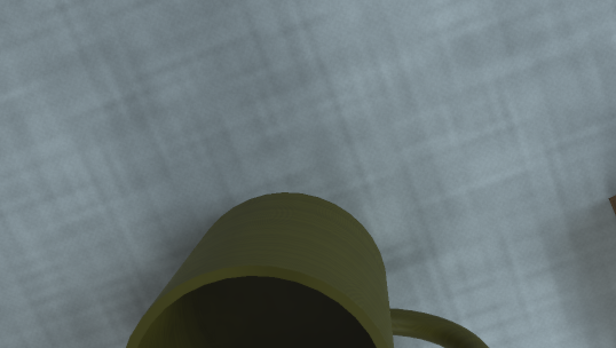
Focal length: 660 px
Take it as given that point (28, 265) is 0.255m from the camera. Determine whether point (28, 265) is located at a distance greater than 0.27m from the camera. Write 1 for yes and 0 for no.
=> 0
